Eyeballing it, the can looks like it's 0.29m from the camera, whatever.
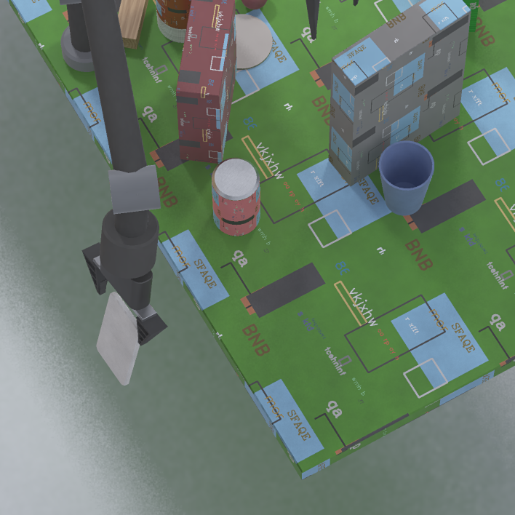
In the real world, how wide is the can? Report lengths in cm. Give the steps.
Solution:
Depth: about 419.6 cm
Edge pixels: (213, 197), (259, 196)
Span in the image = sqrt((259 - 213)^2 + (197 - 196)^2) = 46 px
Focal length: about 3050 px
Actual span = depth * span in the image / focal length = 419.6 * 46 / 3050 = 6.3 cm
